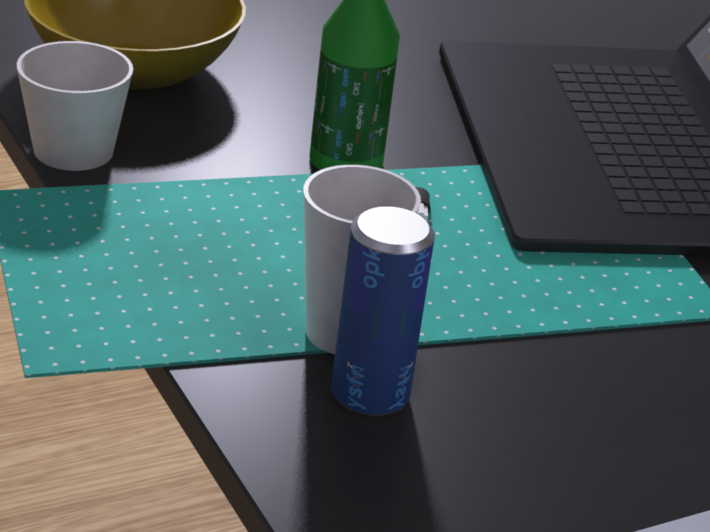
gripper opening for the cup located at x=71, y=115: 0.08 m
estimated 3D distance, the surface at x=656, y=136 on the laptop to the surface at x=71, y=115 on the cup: 0.5 m
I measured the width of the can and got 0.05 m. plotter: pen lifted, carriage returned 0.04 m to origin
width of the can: 0.05 m
